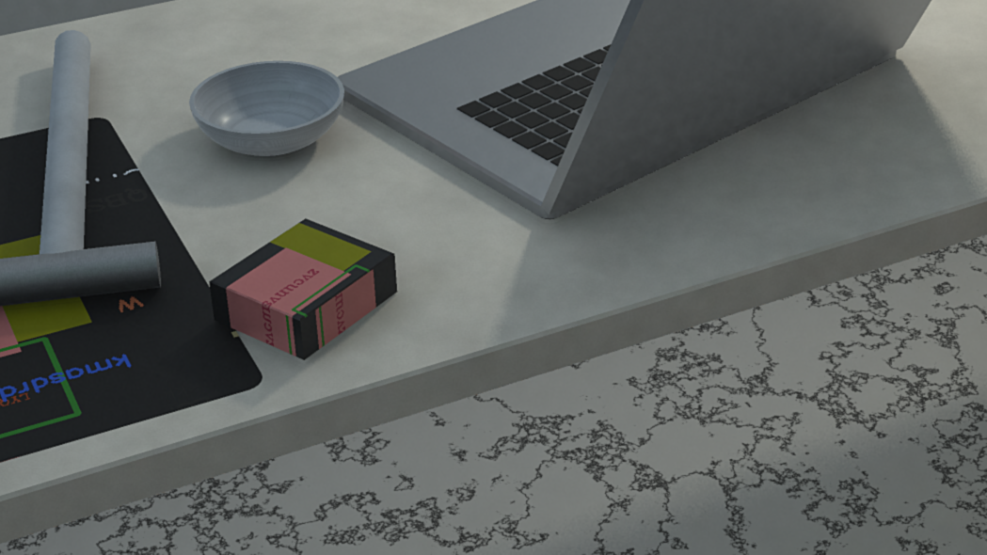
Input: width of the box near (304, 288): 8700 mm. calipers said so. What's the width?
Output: That 8700 mm doesn't fit this picture. I'd estimate 89 mm.
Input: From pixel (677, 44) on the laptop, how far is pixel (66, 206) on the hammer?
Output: 377 mm
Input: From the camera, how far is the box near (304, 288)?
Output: 1007 mm
